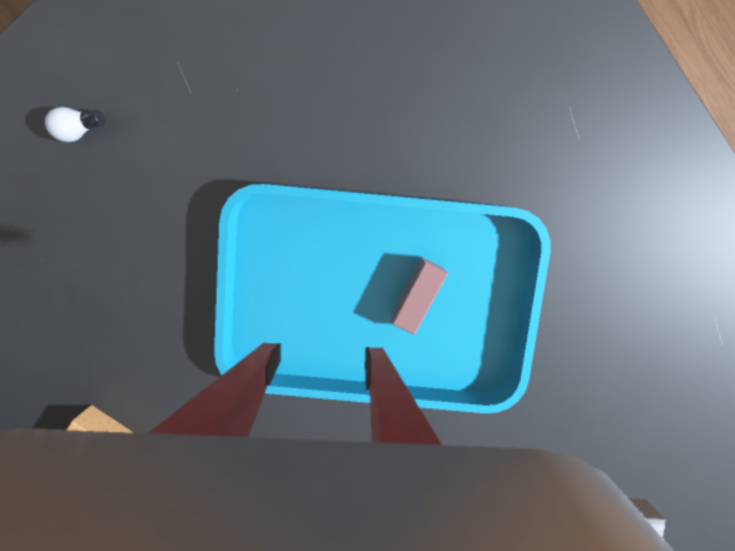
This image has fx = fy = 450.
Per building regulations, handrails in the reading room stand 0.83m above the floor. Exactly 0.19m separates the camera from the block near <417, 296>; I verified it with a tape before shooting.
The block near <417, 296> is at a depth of 0.19m.
